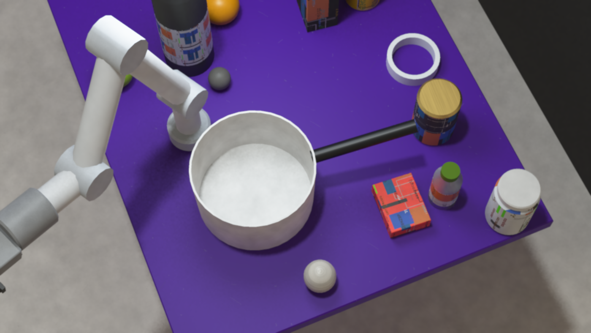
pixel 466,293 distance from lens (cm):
232
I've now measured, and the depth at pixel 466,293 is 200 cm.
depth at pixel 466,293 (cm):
200
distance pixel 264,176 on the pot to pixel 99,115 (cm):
36
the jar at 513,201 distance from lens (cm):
141
